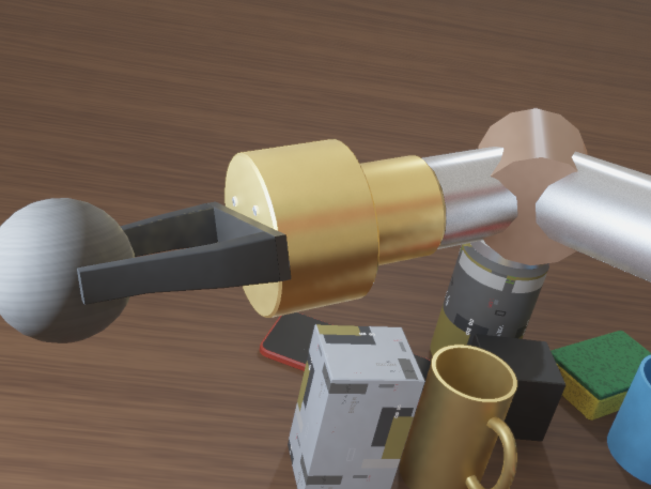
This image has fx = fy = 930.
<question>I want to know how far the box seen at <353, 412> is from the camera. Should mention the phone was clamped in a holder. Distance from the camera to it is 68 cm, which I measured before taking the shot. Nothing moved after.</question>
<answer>68 cm</answer>
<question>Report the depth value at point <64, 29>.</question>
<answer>Approx. 147.4 cm</answer>
